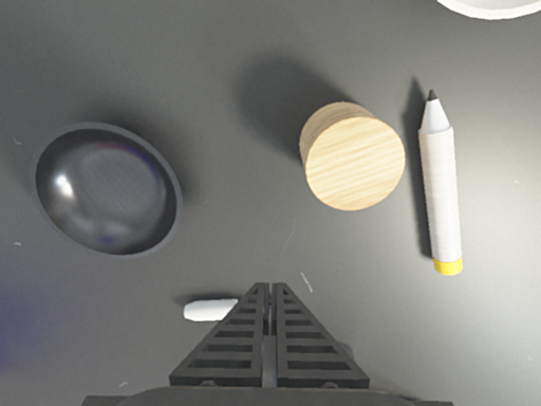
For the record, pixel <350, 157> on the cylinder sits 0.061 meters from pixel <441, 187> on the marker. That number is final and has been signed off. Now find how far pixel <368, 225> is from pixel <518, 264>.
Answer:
0.099 meters
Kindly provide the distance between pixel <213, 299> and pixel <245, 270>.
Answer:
0.032 meters
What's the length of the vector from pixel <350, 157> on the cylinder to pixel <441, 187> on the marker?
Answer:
0.061 meters
